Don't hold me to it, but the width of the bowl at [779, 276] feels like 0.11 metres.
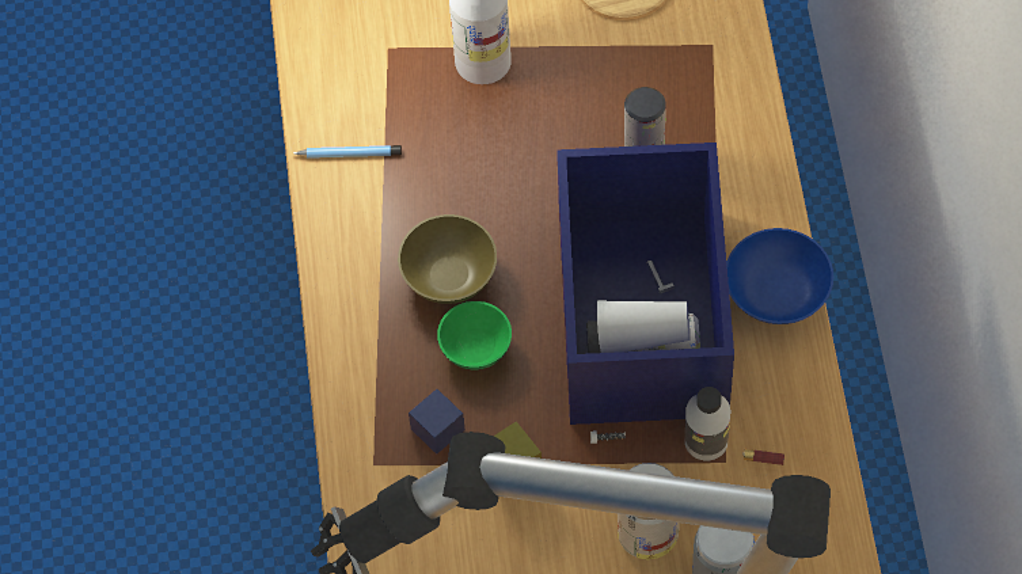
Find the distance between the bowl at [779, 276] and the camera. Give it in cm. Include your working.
Physical size ≈ 13.3 cm
Edges: (728, 276), (832, 276)
Size in the image = 832 − 728 = 104 px
Focal length ≈ 2720 px
Distance = focal length × physical size / size in the image = 2720 × 13.3 / 104 = 347.8 cm
